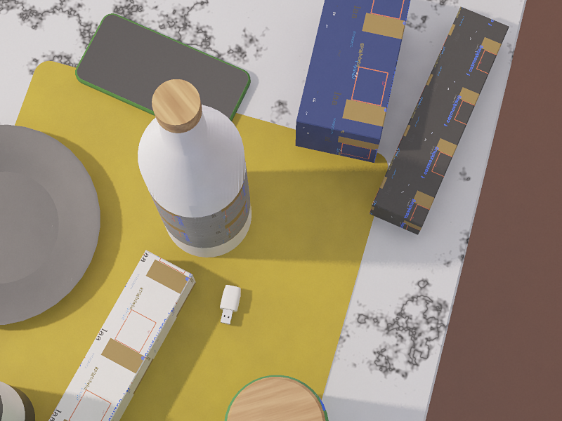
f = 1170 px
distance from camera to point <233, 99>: 41 inches.
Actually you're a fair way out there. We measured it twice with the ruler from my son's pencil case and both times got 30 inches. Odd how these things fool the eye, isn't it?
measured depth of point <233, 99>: 30 inches.
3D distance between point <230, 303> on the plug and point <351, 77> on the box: 6 inches.
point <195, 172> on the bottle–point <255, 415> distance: 5 inches.
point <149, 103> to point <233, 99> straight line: 2 inches.
